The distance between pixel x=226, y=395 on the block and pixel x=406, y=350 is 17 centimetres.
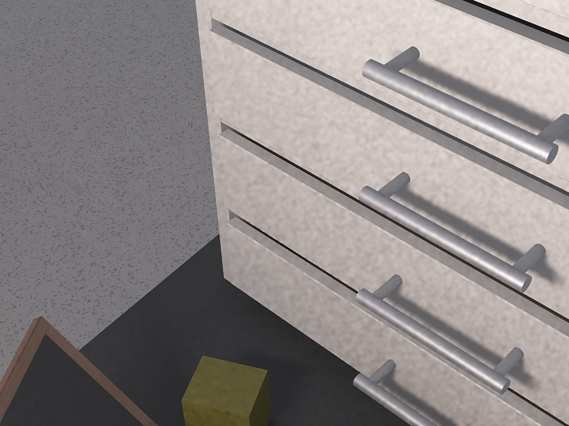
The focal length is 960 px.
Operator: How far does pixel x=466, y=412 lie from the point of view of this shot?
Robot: Depth: 86.7 centimetres.
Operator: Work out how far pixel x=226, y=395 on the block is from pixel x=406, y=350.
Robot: 17 centimetres
